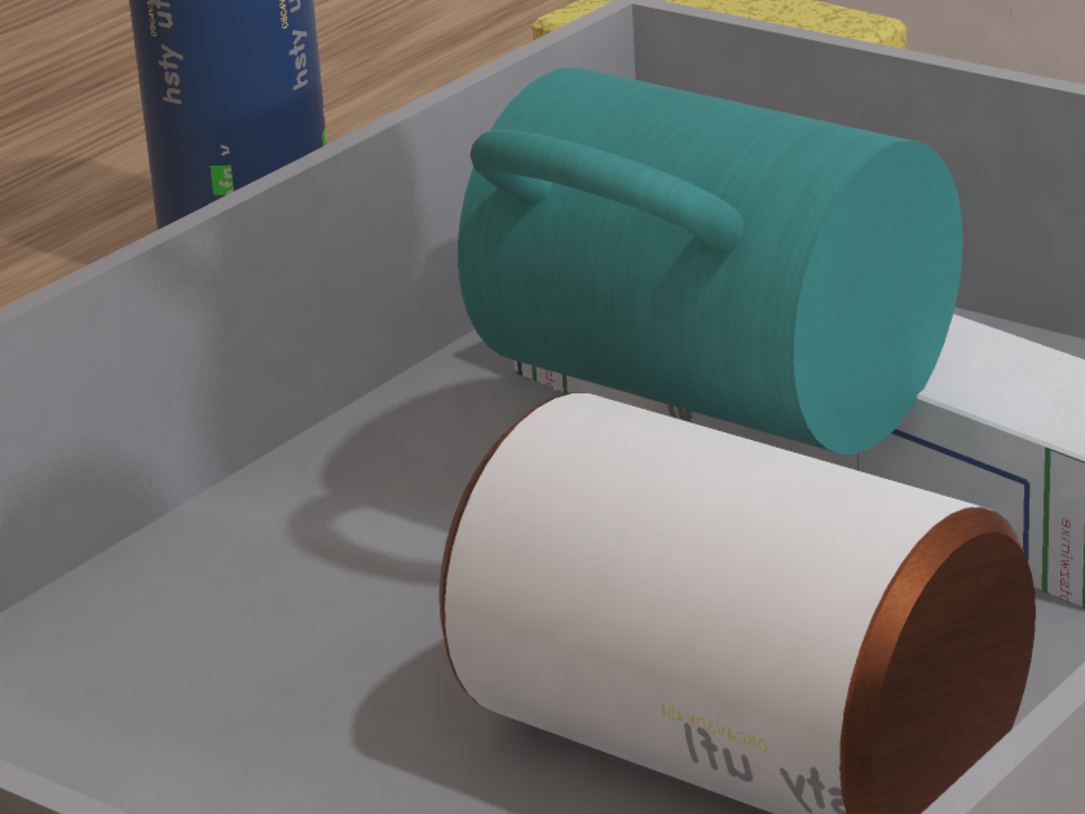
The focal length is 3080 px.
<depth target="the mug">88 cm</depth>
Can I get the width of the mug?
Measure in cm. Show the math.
Distance from the camera ~ 88.0 cm (as stated)
Opposite edges: (674, 405), (740, 104)
Size in pixels = sqrt((740 - 674)**2 + (405 - 104)**2) = 308 px
True size = distance from the camera * size in pixels / focal length = 88.0 * 308 / 3080 = 8.8 cm
